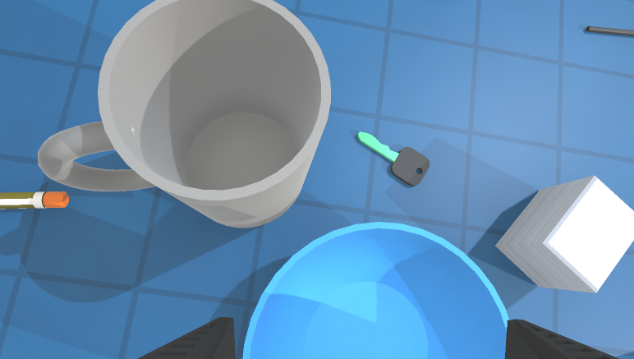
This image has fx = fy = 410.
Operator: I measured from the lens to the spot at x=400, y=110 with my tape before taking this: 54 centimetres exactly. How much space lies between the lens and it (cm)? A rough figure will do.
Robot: 54 centimetres.
